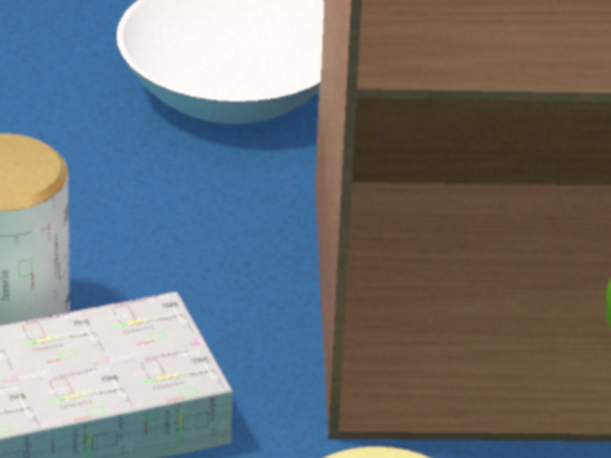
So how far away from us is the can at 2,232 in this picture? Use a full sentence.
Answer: Measured from the camera, the can at 2,232 is 1.76m away.
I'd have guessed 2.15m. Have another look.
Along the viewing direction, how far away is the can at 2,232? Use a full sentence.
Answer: Seen from the camera, the can at 2,232 lies at a depth of 1.76m.
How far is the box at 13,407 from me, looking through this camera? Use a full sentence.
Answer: The range from the camera to the box at 13,407 is 1.71m.
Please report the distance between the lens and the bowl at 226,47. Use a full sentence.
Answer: The bowl at 226,47 has a depth from the camera of 2.08m.
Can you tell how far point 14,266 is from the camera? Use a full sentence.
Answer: The distance between the lens and point 14,266 is 1.77m.
